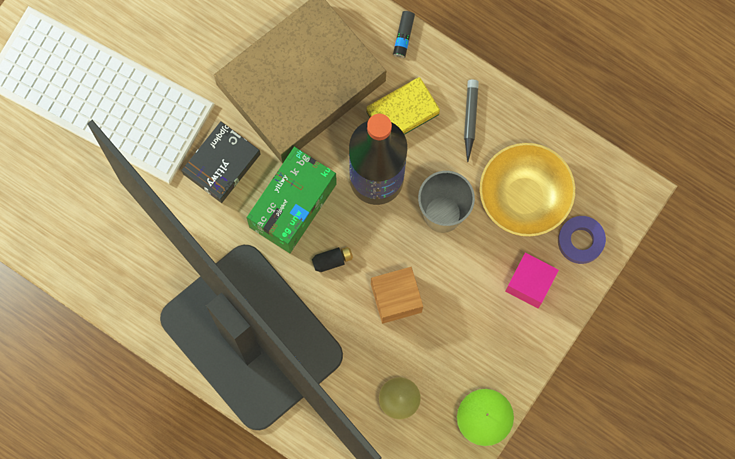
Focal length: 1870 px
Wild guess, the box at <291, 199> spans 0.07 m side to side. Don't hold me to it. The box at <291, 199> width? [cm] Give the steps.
Depth ≈ 253.8 cm
Edge pixels: (269, 184), (315, 215)
Span in the image = √((315 − 269)² + (215 − 184)²) = 55 px
Real span = depth × span in the image ÷ focal length = 253.8 × 55 ÷ 1870 = 7.5 cm
